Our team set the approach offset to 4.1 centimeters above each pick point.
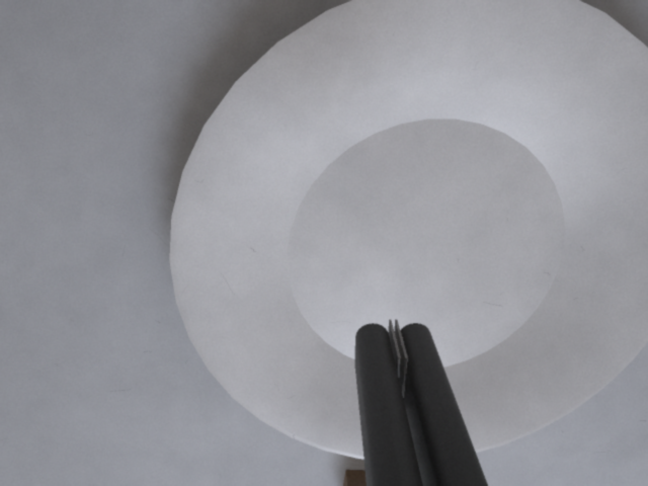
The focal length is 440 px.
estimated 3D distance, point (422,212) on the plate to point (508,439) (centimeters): 14
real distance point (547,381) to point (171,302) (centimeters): 20
